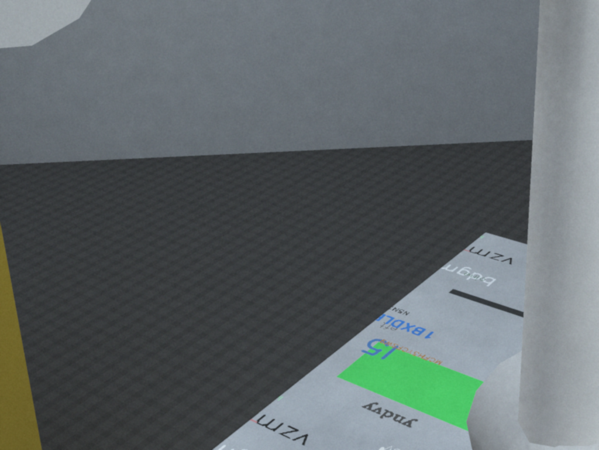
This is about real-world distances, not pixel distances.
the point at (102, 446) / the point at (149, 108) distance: 56.8 inches
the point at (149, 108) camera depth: 124.6 inches
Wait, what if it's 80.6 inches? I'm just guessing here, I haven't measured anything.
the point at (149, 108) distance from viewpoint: 124.6 inches
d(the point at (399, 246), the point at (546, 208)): 89.3 inches
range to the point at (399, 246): 104.6 inches
